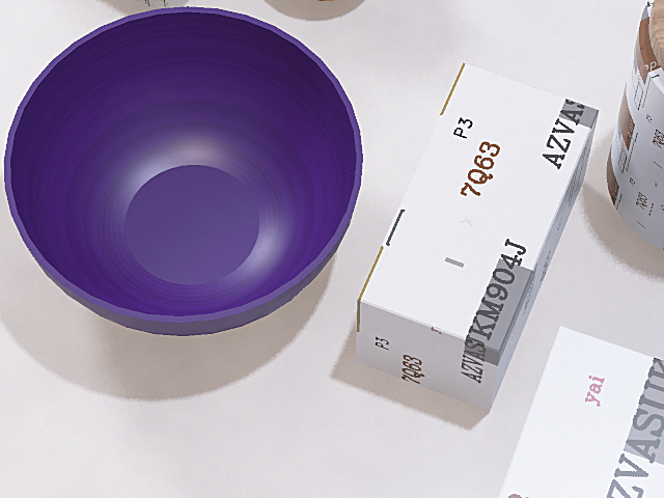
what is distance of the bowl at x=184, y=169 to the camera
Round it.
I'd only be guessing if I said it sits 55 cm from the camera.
Around 105 cm.

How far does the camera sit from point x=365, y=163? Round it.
About 105 cm from the camera.

